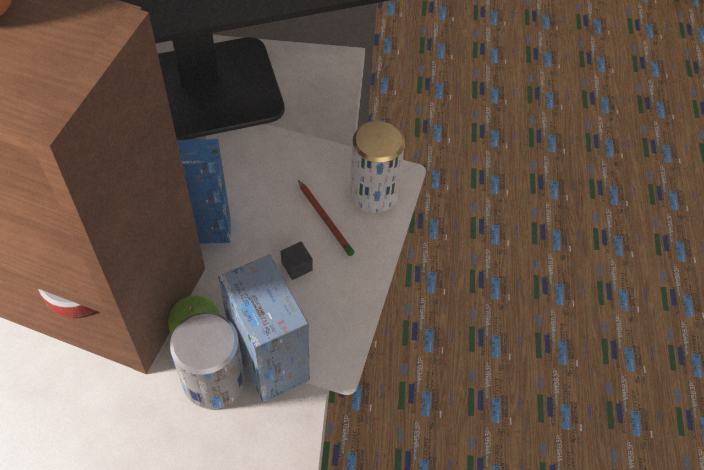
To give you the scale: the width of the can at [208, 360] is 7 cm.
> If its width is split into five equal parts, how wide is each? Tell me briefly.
It works out to 1.4 cm.
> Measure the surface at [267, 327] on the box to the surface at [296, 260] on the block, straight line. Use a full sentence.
From the surface at [267, 327] on the box to the surface at [296, 260] on the block it is 19.8 cm.
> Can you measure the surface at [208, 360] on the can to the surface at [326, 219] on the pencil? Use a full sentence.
The surface at [208, 360] on the can and the surface at [326, 219] on the pencil are 29.7 cm apart.
